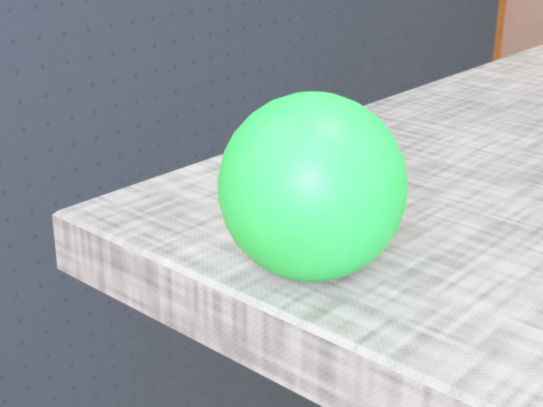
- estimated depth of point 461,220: 34.4 cm.
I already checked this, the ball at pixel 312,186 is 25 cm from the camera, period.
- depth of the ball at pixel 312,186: 25 cm.
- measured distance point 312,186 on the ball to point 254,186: 1.9 cm.
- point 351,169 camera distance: 25.2 cm.
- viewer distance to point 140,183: 37.5 cm.
